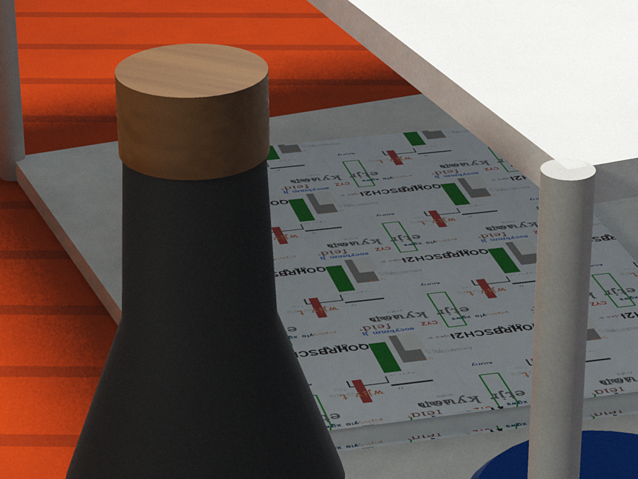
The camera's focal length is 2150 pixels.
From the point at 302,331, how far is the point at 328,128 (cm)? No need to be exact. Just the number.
22
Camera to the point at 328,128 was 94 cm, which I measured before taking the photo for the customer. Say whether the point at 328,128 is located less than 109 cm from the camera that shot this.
Yes.
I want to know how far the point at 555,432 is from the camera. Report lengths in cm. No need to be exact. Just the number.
45
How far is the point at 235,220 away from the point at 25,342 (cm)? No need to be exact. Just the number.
39
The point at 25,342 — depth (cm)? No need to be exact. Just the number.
78
